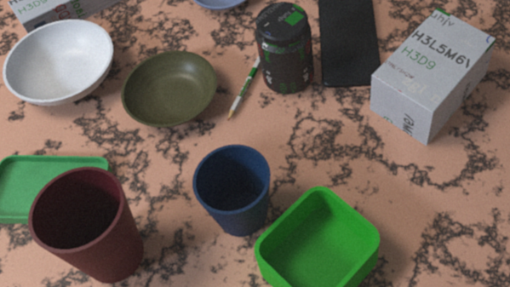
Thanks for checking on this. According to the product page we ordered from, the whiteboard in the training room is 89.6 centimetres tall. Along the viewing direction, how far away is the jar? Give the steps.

True size: about 5.7 cm
Endpoints: (258, 49), (311, 46)
Size in the image = sqrt((311 - 258)^2 + (49 - 46)^2) = 53 px
Focal length: about 600 px
Depth = focal length * true size / size in the image = 600 * 5.7 / 53 = 64.5 cm
